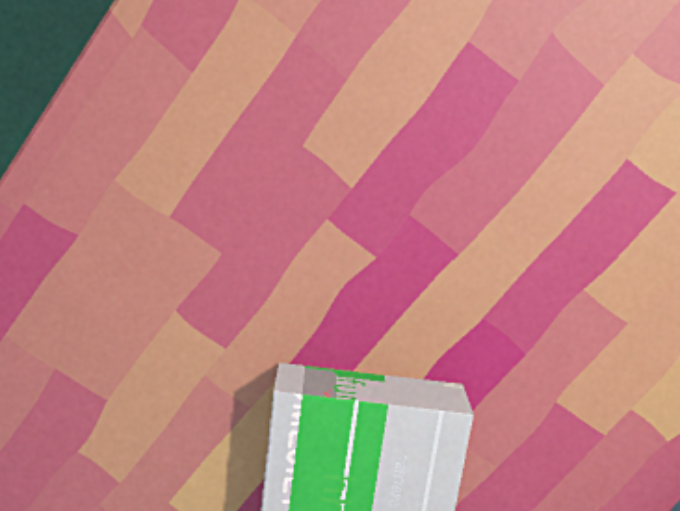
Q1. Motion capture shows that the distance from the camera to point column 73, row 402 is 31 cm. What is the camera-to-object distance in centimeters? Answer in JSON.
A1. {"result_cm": 31}

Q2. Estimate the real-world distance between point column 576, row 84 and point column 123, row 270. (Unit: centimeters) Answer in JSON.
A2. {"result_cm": 17.3}

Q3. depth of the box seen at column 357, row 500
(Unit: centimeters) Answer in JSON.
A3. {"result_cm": 28.9}

